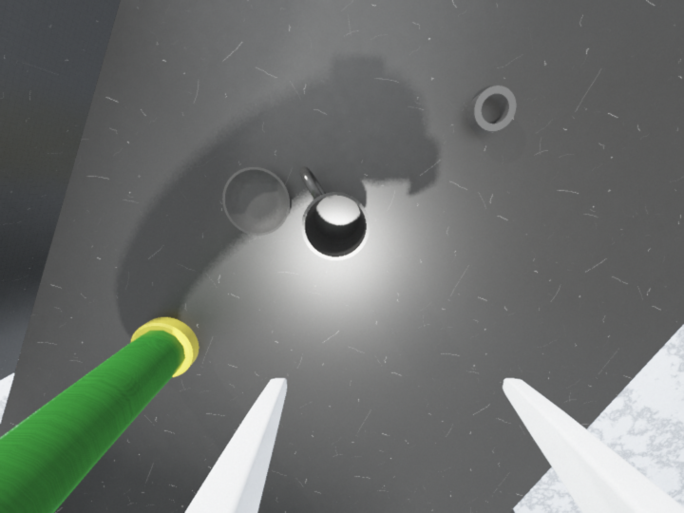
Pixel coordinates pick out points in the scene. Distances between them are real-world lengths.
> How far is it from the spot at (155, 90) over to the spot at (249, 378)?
Approx. 412 millimetres.
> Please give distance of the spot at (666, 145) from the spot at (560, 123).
Approx. 141 millimetres.
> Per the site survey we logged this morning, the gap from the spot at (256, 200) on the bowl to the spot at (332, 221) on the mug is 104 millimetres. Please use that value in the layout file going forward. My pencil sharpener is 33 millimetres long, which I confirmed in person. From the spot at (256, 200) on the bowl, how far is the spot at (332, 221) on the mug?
104 millimetres.
